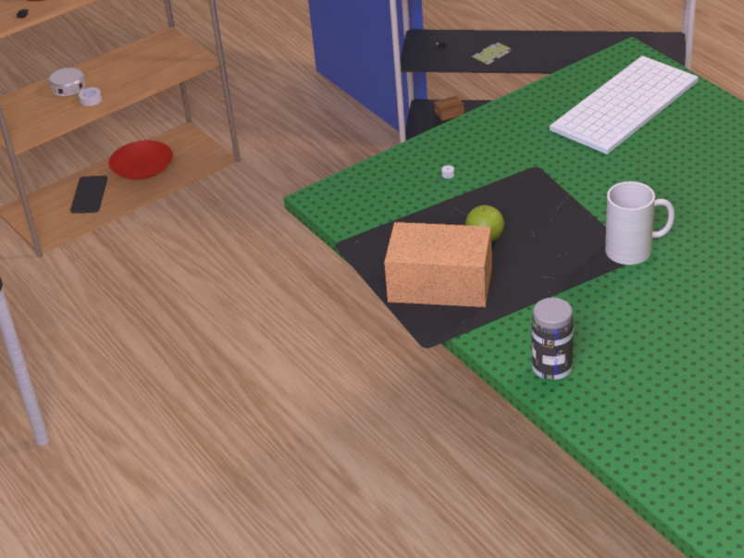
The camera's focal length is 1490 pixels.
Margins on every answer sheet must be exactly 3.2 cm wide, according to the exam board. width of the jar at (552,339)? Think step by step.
Distance ≈ 221.3 cm
Edge pixels: (532, 338), (573, 338)
Span in the image = 573 - 532 = 41 px
Actual span = distance * span in the image / focal length = 221.3 * 41 / 1490 = 6.1 cm
